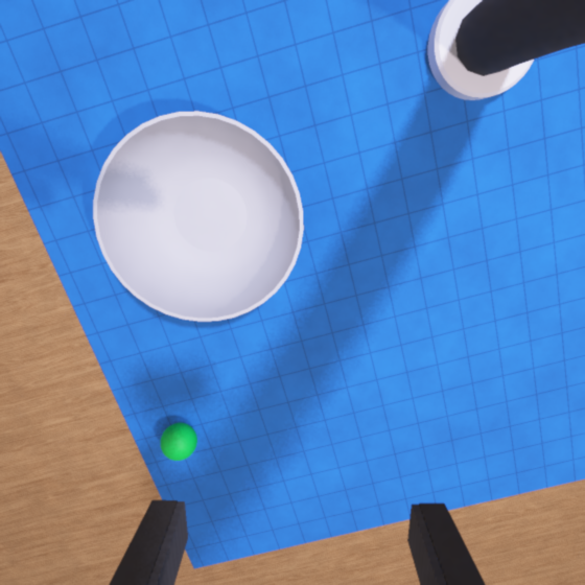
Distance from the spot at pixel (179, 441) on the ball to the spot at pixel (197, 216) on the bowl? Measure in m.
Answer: 0.238
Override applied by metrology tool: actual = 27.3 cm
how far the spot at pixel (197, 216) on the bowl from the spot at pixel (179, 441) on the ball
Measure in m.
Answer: 0.273
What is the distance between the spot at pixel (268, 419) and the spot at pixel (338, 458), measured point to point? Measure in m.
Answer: 0.113
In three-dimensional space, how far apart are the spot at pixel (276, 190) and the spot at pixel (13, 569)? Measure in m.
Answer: 2.075
